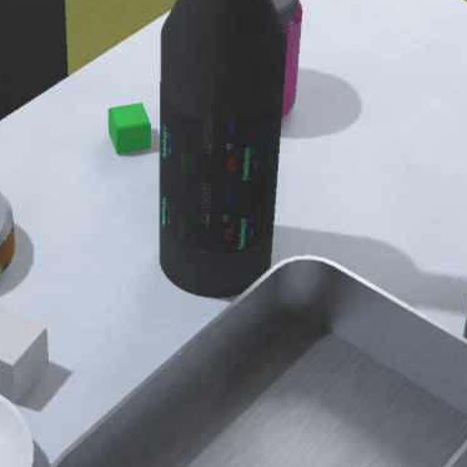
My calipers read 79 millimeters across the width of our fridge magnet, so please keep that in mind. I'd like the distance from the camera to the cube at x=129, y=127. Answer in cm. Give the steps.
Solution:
Real span ≈ 3.1 cm
Edge pixels: (108, 131), (150, 124)
Span in pixels = √((150 - 108)² + (131 - 124)²) = 43 px
Focal length ≈ 1460 px
Depth = focal length · real span / span in pixels = 1460 · 3.1 / 43 = 105.3 cm
